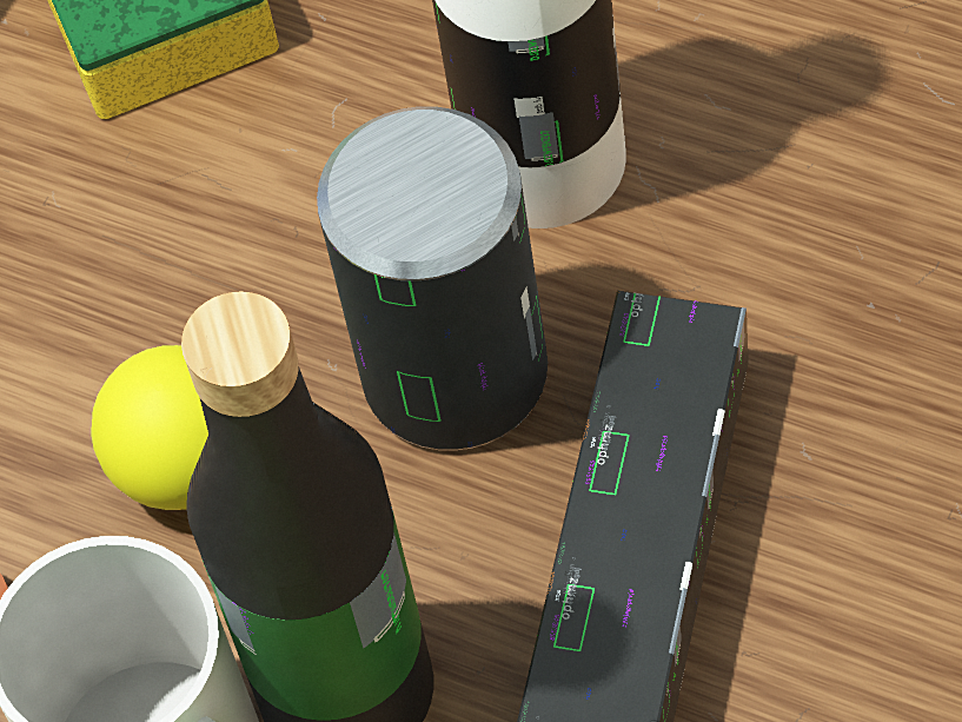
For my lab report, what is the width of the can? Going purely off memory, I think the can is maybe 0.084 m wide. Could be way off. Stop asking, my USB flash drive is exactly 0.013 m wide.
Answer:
approx. 0.064 m
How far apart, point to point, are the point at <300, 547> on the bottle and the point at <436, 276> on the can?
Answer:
approx. 0.121 m
